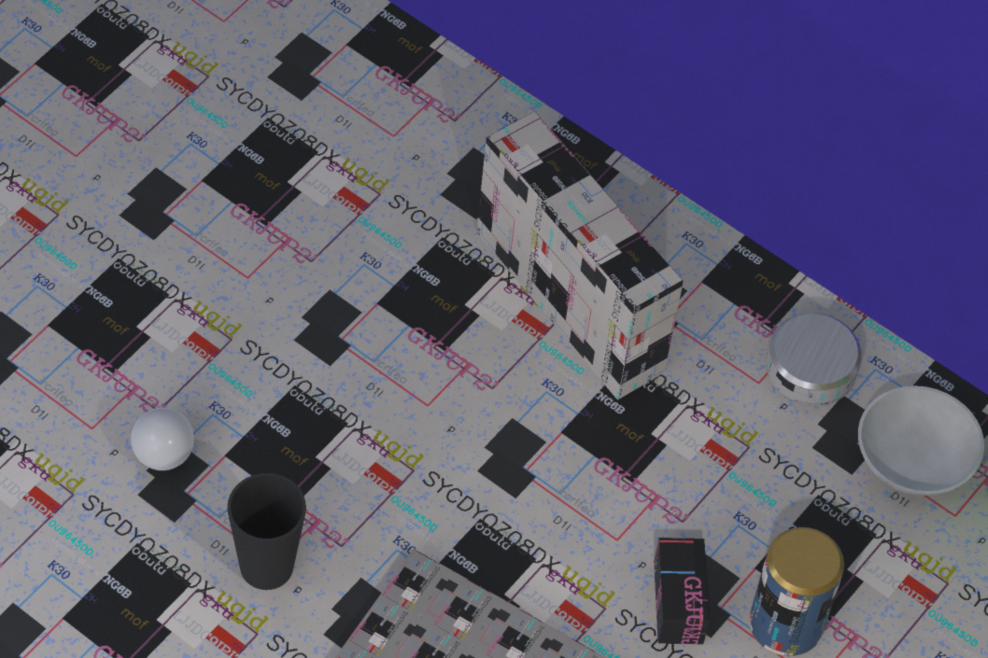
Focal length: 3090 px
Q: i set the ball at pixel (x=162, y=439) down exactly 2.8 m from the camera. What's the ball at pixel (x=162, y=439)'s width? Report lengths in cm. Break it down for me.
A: Depth ≈ 280.0 cm, as given
Endpoints: (131, 439), (193, 439)
Span in pixels = 193 − 131 = 62 px
Actual span = depth × span in pixels ÷ focal length = 280.0 × 62 ÷ 3090 = 5.6 cm
